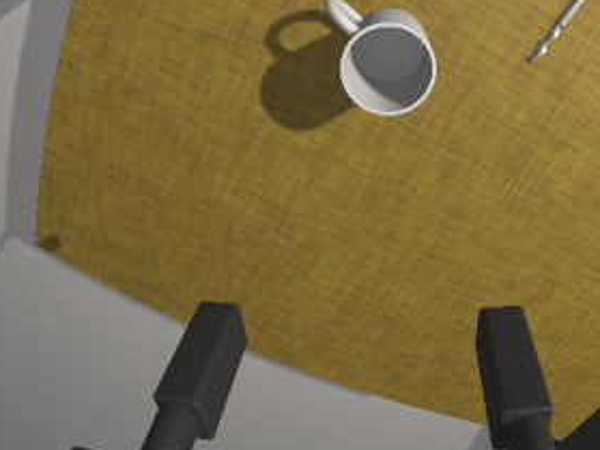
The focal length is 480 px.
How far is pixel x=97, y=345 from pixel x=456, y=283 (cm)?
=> My estimate is 184.4 cm.
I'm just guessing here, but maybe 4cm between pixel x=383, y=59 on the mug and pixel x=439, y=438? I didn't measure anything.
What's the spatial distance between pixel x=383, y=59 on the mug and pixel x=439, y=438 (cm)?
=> 196.7 cm
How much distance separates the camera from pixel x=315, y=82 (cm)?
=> Estimated at 46.4 cm.
